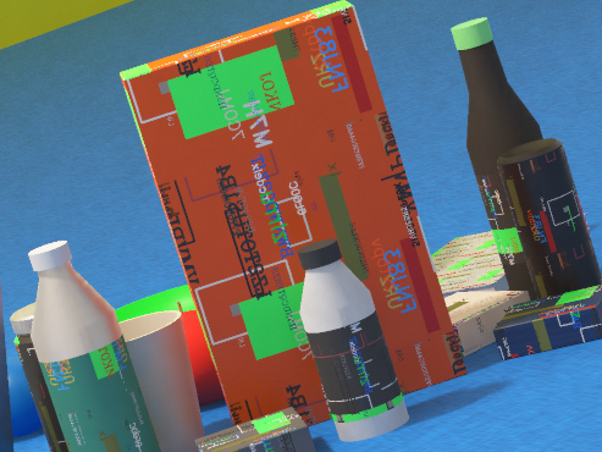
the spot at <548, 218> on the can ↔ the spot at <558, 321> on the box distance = 11 centimeters
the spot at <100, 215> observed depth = 377 centimeters
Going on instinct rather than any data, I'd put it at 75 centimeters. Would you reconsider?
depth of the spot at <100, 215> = 377 centimeters
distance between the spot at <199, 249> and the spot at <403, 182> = 16 centimeters
